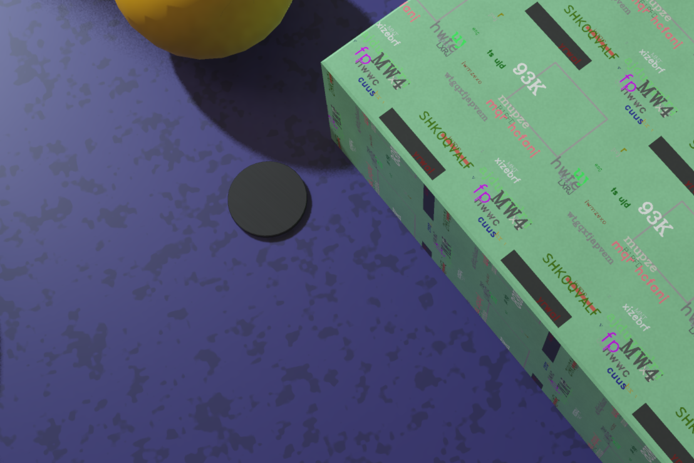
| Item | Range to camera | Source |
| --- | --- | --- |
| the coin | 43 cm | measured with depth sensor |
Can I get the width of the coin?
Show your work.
Distance: about 43.0 cm (given)
Opposite edges: (227, 199), (307, 199)
Span in pixels = 307 - 227 = 80 px
Focal length: about 1360 px
Physical span = distance * span in pixels / focal length = 43.0 * 80 / 1360 = 2.5 cm
